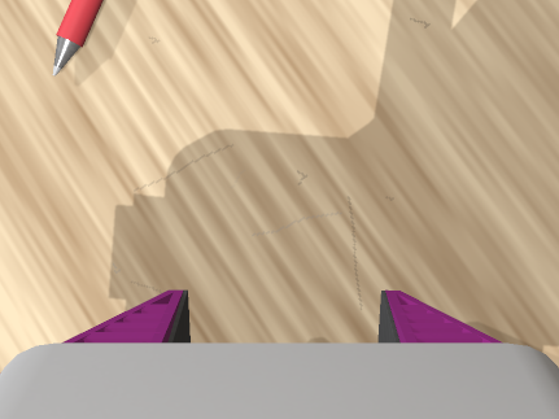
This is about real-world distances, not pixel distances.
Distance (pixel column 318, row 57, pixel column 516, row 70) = 5.2cm
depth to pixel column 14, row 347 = 18.3cm
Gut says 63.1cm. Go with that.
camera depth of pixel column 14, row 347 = 18.3cm
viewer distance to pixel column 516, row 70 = 16.1cm
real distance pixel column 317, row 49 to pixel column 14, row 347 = 11.7cm
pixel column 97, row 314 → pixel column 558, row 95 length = 13.5cm
